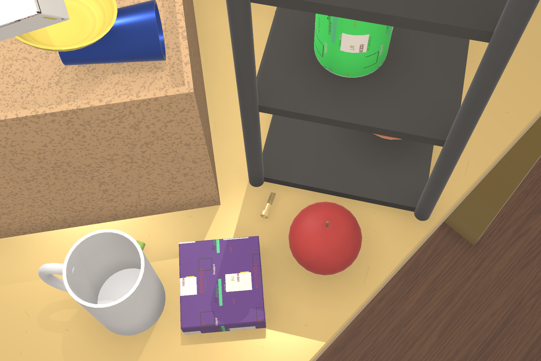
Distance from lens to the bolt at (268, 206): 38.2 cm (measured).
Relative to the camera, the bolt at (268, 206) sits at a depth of 38.2 cm.
